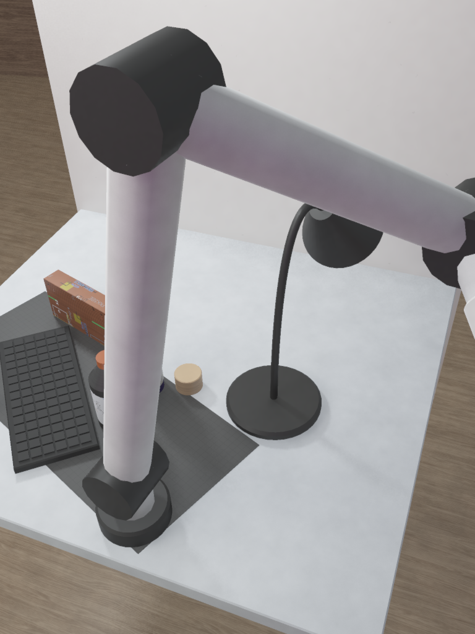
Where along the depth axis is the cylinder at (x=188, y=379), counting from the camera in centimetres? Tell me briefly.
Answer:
I'd say 108.9 centimeters.
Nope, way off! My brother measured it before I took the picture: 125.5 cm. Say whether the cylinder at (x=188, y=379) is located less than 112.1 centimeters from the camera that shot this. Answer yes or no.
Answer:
No.
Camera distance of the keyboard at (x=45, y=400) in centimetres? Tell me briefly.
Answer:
The camera is 125.1 centimeters from the keyboard at (x=45, y=400).
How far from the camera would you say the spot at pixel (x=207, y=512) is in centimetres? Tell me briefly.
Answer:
107.8 centimeters.
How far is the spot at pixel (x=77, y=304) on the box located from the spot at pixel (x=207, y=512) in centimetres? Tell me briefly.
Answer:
I get 53.3 centimeters.
